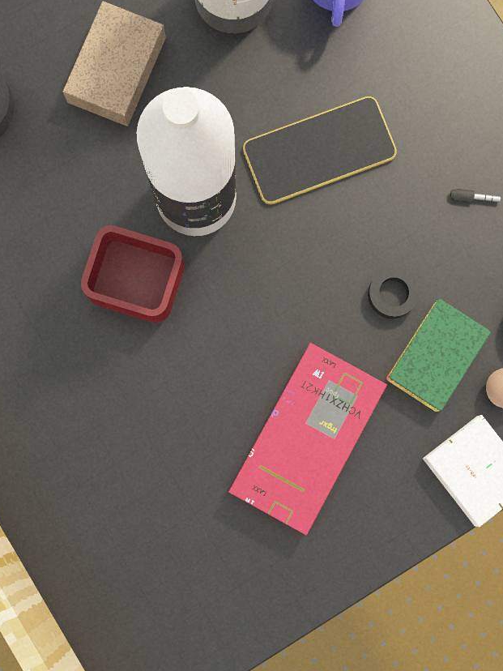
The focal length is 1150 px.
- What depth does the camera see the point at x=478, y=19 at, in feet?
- It's roughly 4.3 feet from the lens.
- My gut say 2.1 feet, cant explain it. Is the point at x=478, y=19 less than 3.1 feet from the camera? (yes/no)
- No.
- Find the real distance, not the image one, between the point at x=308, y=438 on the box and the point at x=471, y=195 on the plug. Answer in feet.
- The distance is about 1.1 feet.
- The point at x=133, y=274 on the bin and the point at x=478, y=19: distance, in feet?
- Looks like 1.6 feet.
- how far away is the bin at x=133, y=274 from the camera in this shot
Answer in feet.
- Close to 4.1 feet.
